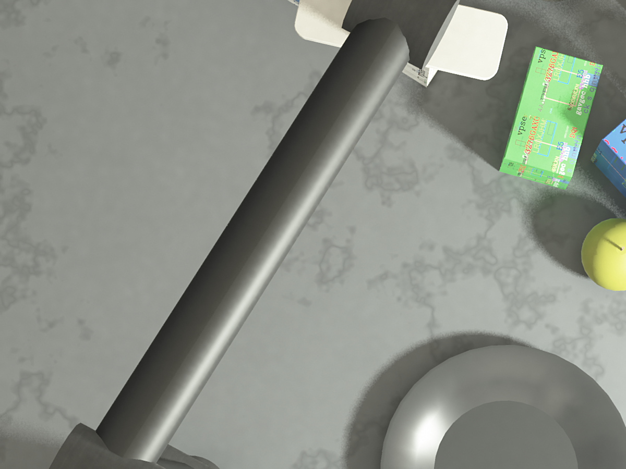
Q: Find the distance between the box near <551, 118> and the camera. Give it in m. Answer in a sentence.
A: The box near <551, 118> sits 2.11 m from the camera.
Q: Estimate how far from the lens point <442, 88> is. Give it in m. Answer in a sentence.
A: Point <442, 88> sits 2.18 m from the camera.
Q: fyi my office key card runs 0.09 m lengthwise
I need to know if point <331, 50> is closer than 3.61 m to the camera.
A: yes
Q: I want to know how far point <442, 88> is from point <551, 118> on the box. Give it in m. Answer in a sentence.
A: Taking depth into account, point <551, 118> on the box and point <442, 88> are 0.12 m apart.
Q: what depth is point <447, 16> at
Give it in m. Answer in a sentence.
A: The camera depth at point <447, 16> is 1.53 m.
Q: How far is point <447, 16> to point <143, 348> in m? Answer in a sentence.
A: Point <447, 16> and point <143, 348> are 0.7 m apart.
